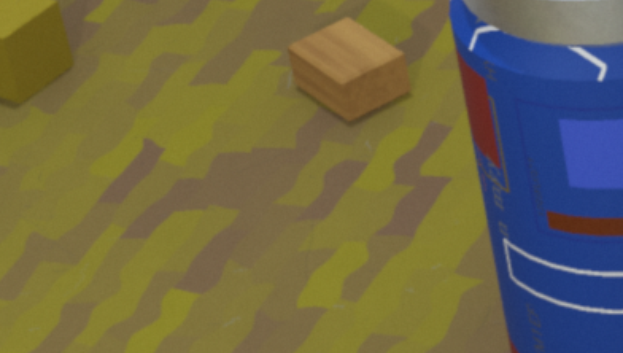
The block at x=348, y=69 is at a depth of 84.6 cm.
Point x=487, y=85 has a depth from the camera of 68 cm.
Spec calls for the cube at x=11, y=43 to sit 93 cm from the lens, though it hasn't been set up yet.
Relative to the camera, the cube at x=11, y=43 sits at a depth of 87.9 cm.
